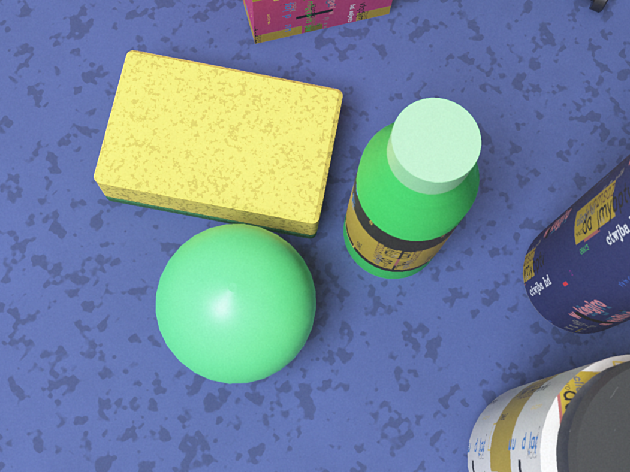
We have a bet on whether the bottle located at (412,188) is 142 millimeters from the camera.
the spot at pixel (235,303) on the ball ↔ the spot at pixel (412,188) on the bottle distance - 80 millimeters.
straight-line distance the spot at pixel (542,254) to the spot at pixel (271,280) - 118 millimeters.
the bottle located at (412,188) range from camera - 289 millimeters.
